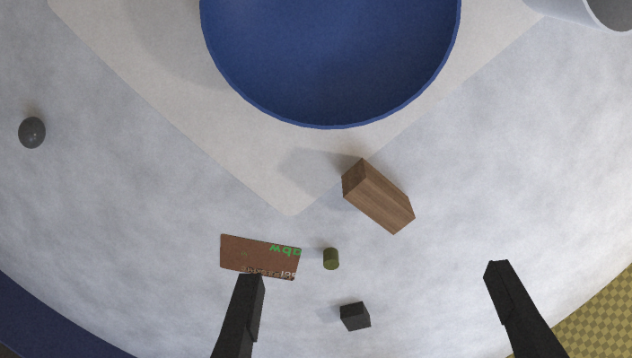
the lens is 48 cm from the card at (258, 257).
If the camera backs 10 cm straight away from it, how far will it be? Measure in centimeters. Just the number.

58

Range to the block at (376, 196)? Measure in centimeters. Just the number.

36.5

